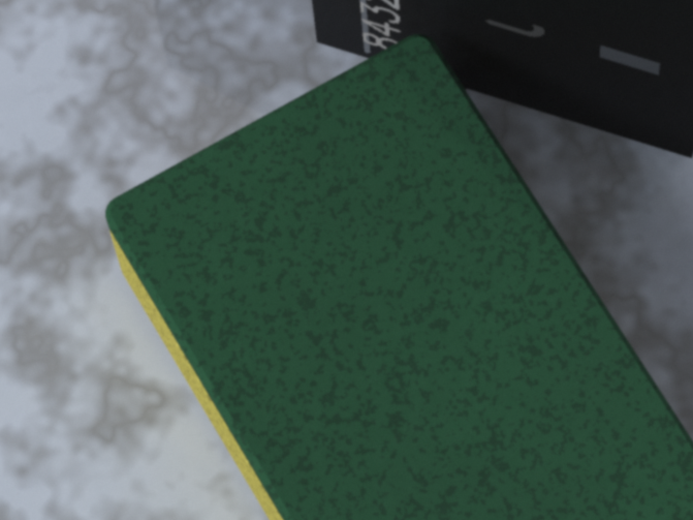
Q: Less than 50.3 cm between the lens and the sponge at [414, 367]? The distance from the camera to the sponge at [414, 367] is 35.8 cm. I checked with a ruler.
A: Yes.
